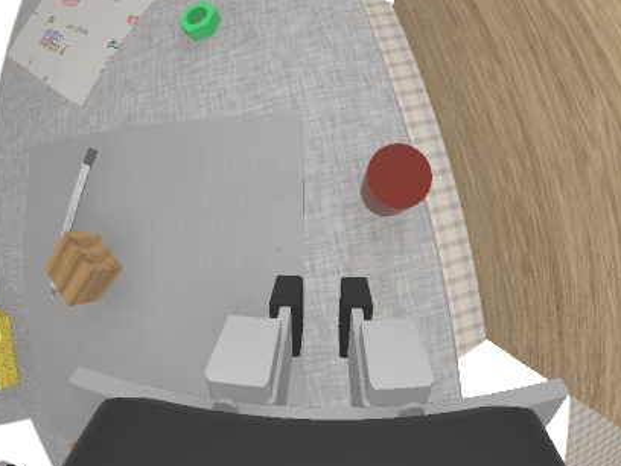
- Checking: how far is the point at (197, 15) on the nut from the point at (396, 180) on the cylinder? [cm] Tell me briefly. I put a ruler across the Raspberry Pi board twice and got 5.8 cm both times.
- About 19.1 cm, straight-line.
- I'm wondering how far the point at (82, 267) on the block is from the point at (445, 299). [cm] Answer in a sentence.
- It comes to 21.7 cm.
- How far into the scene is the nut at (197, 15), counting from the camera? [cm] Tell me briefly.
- 19.2 cm from the camera.
